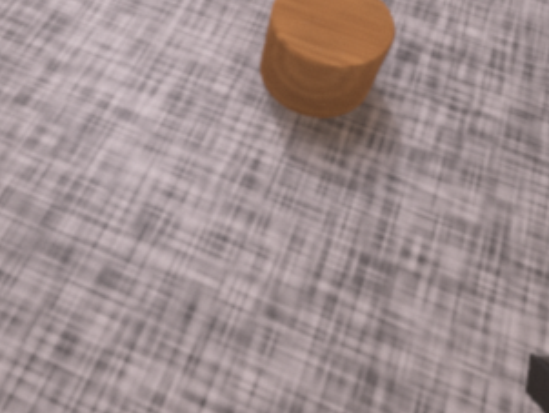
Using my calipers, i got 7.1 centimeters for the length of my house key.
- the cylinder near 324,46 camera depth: 21.5 centimeters
